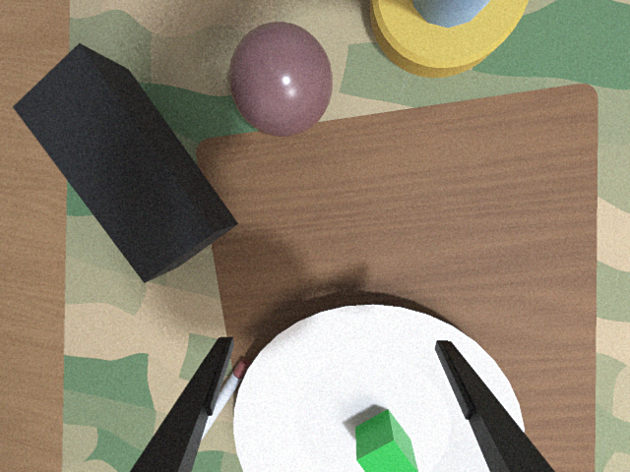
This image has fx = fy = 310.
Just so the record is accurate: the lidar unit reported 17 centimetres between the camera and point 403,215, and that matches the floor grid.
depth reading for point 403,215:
17 centimetres.
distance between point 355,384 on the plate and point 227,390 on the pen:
8 centimetres.
